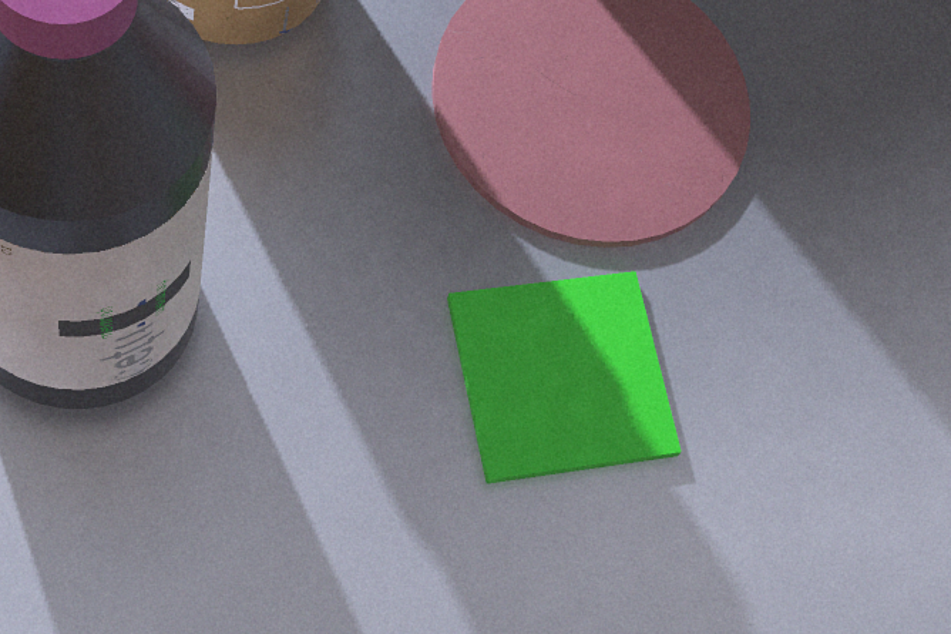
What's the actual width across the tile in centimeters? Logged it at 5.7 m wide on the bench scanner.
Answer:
Roughly 5.7 cm. The 5.7 m figure must have the wrong number or unit.
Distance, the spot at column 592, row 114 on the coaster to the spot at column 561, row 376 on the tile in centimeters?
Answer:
Approximately 8.7 cm.
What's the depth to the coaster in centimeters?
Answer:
Approximately 56.3 cm.
